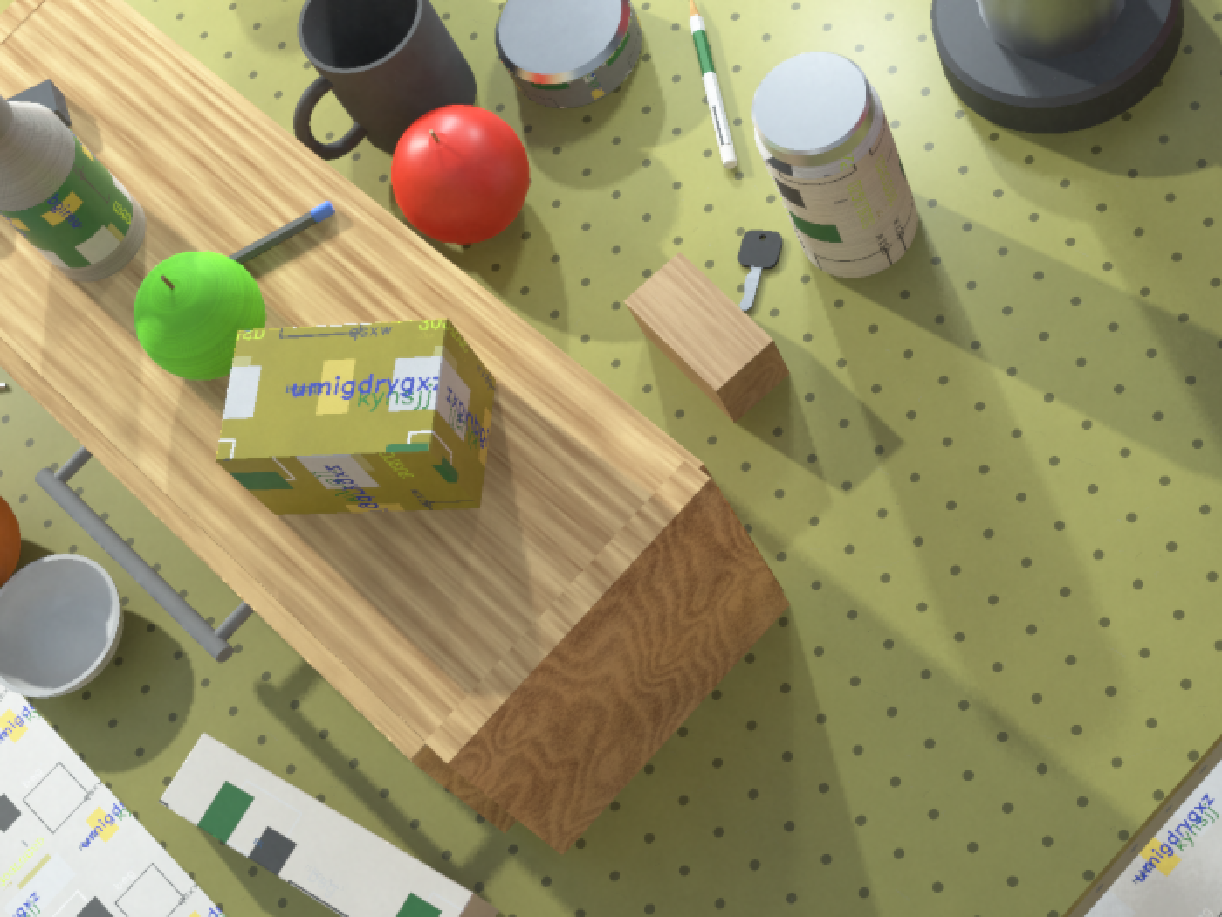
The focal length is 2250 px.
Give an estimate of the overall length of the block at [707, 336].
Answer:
9cm
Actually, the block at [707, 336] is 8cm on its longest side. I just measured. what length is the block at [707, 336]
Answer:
8cm
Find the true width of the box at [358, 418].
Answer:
11cm
